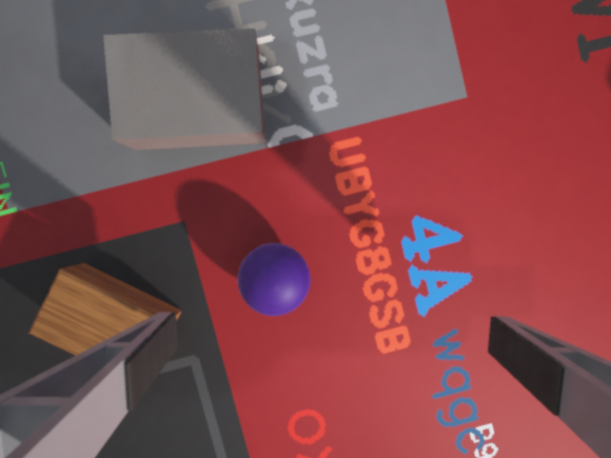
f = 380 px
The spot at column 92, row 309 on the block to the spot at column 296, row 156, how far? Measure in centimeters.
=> 9.2
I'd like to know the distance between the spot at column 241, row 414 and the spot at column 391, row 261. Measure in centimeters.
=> 8.6
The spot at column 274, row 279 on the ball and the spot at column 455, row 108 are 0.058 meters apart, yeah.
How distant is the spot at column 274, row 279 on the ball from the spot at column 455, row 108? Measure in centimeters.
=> 5.8
